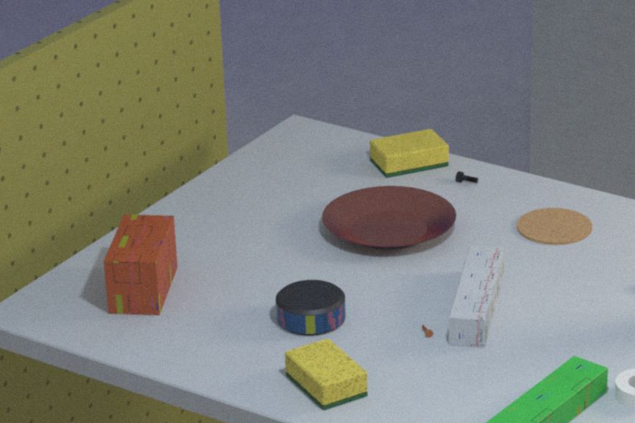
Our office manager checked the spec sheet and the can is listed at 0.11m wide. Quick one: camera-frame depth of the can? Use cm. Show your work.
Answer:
True size ≈ 11.0 cm (given)
Opposite edges: (276, 307), (345, 307)
Size in pixels = 345 - 276 = 69 px
Focal length ≈ 2110 px
Depth = focal length × true size / size in pixels = 2110 × 11.0 / 69 = 336.4 cm
